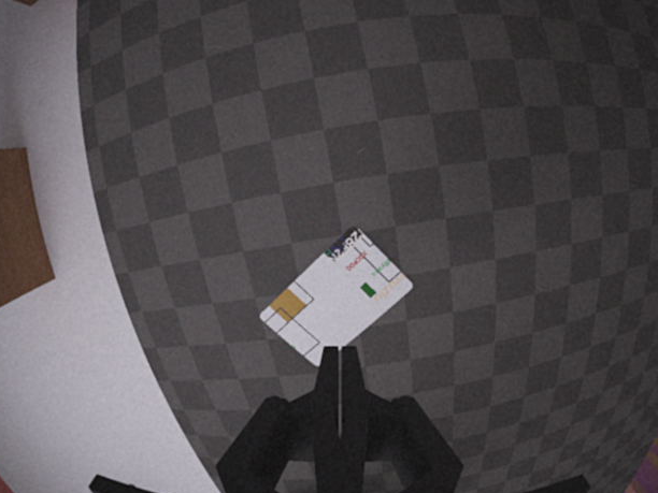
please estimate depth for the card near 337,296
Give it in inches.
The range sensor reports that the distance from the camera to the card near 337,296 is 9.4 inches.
9.4 inches.
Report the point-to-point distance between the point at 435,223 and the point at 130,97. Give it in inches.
9.8 inches.
